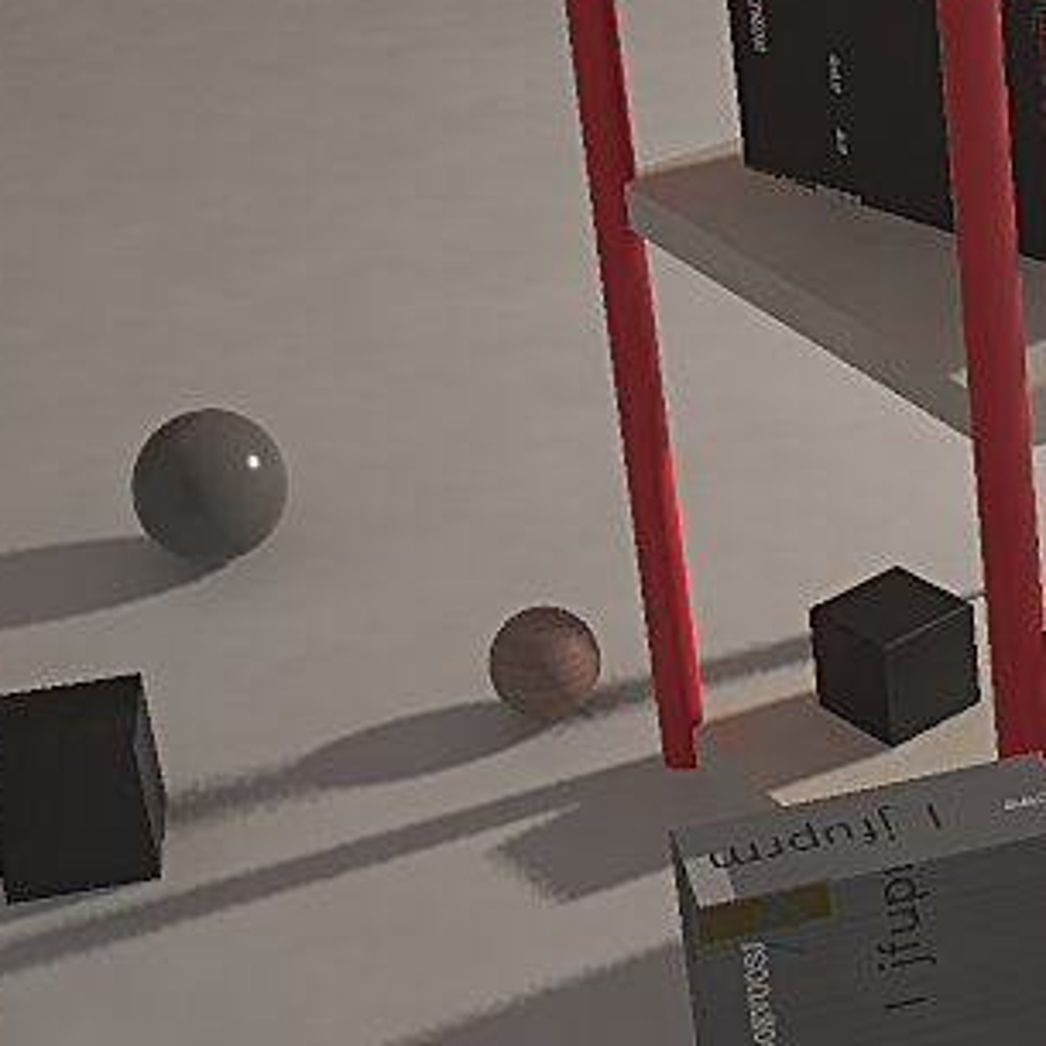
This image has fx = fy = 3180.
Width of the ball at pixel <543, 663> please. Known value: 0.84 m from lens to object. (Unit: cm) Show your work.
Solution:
Depth = 84.0 cm (from the question)
Edges: (488, 663), (598, 663)
Apparent size = 598 − 488 = 110 px
Actual size = depth × apparent size ÷ focal length = 84.0 × 110 ÷ 3180 = 2.9 cm
